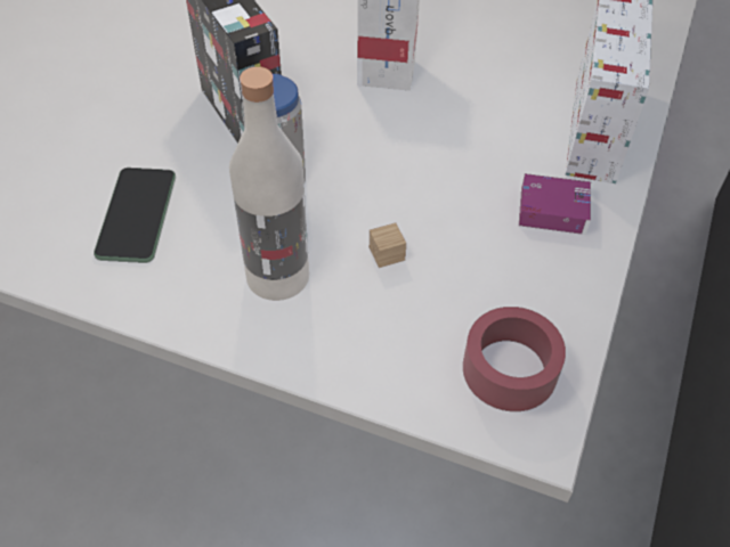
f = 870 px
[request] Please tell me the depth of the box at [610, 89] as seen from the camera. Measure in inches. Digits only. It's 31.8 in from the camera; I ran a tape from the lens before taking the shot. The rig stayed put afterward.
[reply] 31.8
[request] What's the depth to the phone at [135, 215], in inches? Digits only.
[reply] 33.6
